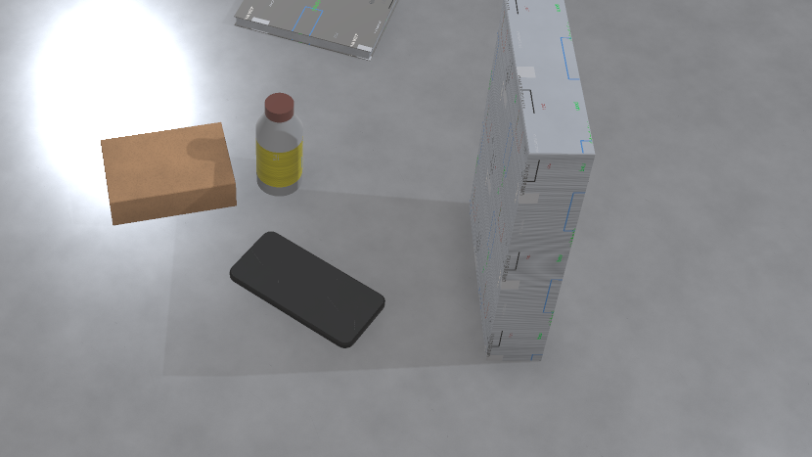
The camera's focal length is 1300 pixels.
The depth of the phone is 130.3 centimetres.
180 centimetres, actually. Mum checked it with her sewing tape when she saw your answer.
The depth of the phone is 180 centimetres.
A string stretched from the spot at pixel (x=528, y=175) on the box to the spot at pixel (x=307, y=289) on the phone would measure 45.4 centimetres.
